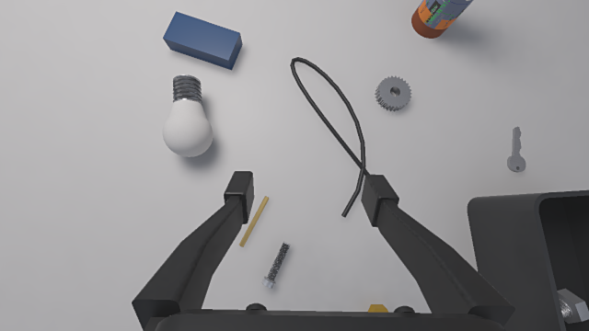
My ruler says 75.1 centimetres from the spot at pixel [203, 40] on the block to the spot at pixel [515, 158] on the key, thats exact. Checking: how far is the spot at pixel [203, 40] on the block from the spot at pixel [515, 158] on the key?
75.1 centimetres

